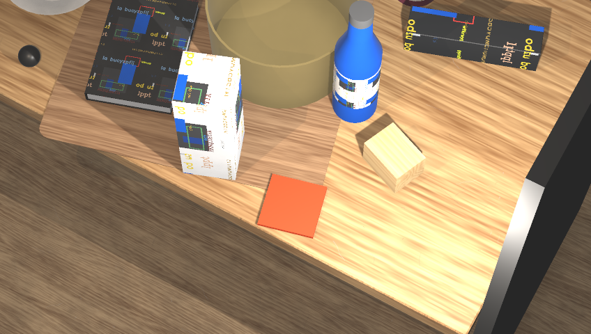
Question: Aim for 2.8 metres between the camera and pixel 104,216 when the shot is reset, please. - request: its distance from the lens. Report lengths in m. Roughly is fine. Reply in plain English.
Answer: Roughly 2.5 metres from the viewpoint.

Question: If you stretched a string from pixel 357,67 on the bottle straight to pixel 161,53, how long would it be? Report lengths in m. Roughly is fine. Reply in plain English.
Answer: About 0.3 metres apart.

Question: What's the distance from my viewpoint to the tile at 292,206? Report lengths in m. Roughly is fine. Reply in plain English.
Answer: It's about 1.9 metres away.

